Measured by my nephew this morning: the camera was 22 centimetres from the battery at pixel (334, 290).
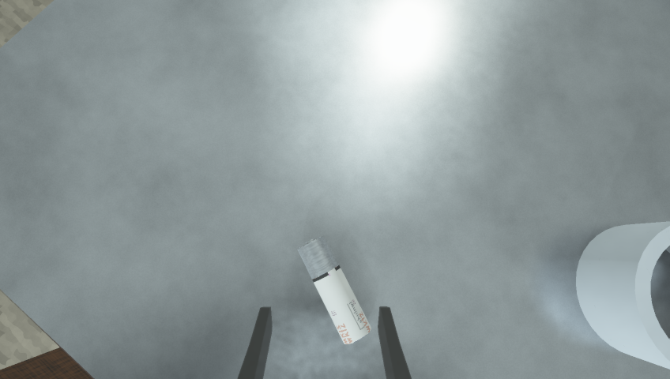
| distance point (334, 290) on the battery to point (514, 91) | 21 centimetres. |
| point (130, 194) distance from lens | 24.7 centimetres. |
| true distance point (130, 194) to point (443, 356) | 25.1 centimetres. |
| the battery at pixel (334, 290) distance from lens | 22 centimetres. |
